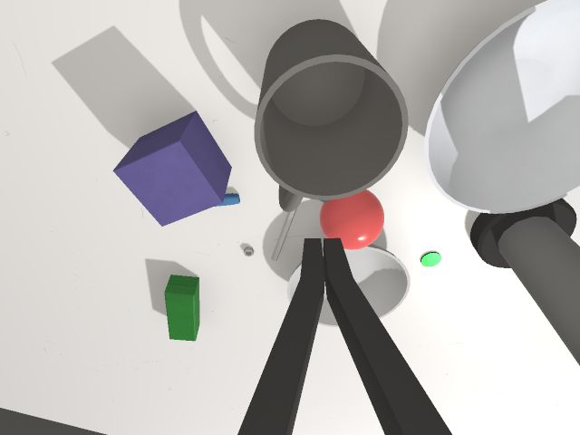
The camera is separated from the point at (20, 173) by 30.3 cm.
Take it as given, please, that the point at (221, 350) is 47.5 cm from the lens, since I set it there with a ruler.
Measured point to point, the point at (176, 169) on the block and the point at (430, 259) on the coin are 27.8 cm apart.
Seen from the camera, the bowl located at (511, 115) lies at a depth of 26.7 cm.
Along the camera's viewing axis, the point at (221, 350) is 47.5 cm out.
